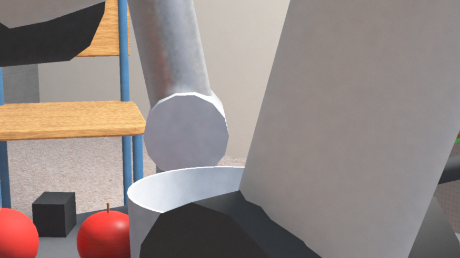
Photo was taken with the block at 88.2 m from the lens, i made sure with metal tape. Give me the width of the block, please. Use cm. 5 centimetres
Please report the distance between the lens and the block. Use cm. I think there's been a mix-up: it looks like 88.2 centimetres, not 88.2 m.
